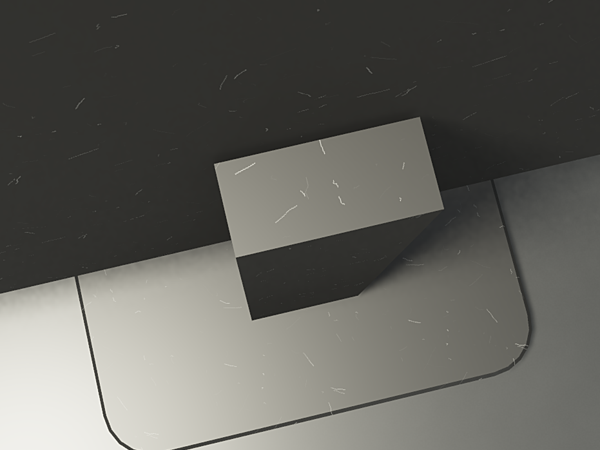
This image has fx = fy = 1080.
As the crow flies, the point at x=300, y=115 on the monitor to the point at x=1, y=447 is 34.9 cm.
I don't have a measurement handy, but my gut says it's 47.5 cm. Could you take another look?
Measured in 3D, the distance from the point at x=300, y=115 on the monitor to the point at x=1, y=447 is 34.9 cm.
